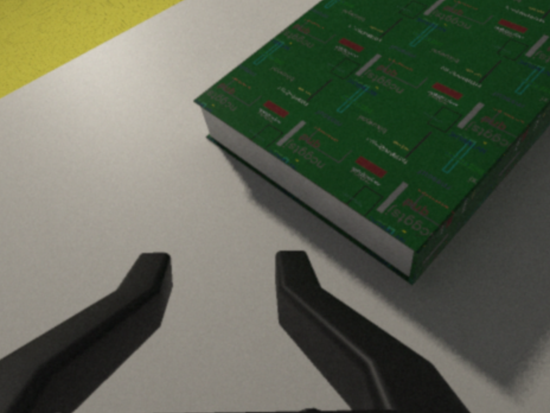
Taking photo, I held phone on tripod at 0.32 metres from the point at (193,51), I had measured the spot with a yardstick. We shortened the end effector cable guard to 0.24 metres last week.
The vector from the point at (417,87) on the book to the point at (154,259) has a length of 0.15 metres.
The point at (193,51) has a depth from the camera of 0.32 metres.
